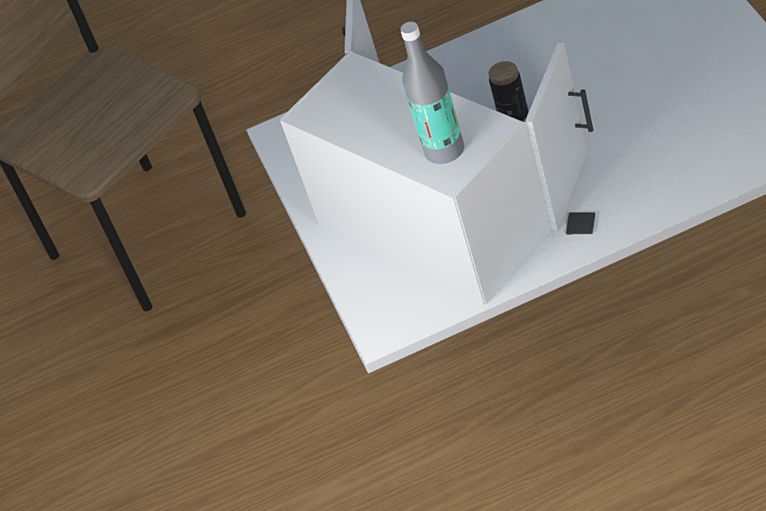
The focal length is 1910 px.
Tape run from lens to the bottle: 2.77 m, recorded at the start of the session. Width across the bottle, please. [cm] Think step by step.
Distance from the camera = 277.0 cm (as stated)
Edges: (408, 98), (447, 86)
Apparent span = √((447 − 408)² + (98 − 86)²) = 41 px
Physical span = distance from the camera × apparent span / focal length = 277.0 × 41 / 1910 = 5.9 cm
